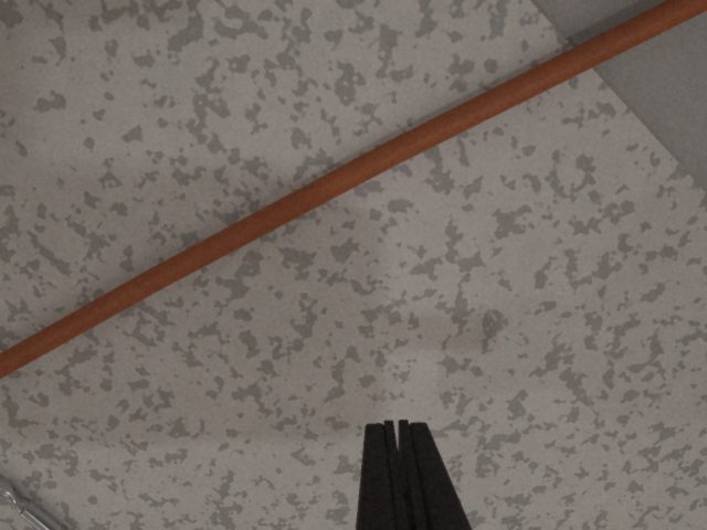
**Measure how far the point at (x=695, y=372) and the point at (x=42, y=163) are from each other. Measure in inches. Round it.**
7 inches.

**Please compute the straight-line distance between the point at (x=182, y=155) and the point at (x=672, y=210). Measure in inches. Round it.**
5 inches.

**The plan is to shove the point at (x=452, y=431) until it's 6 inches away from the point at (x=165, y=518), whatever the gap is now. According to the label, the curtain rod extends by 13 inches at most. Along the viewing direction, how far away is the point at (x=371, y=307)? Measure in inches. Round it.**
5 inches.

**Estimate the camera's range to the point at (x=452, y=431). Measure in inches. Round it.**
6 inches.

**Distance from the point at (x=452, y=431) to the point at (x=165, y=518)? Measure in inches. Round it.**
4 inches.

